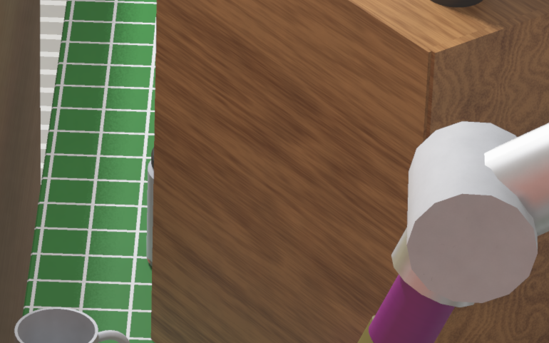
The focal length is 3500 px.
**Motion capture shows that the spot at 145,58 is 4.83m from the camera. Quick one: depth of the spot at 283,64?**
Approximately 3.82m

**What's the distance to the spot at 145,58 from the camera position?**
4.83m

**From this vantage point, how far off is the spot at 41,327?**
Approximately 4.13m

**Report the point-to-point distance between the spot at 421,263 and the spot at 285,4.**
Approximately 0.59m

